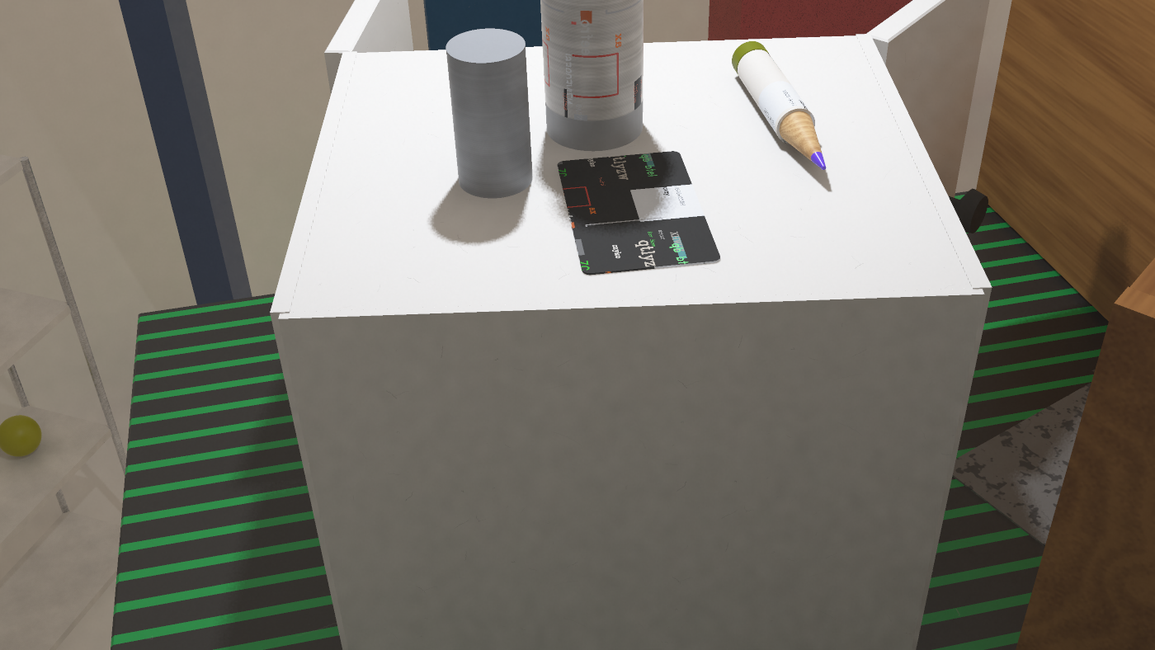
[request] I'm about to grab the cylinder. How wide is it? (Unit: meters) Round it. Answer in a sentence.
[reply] The true width of the cylinder is 0.03 m.
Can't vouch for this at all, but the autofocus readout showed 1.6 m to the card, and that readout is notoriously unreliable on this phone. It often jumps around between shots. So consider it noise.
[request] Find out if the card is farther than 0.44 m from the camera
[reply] Yes
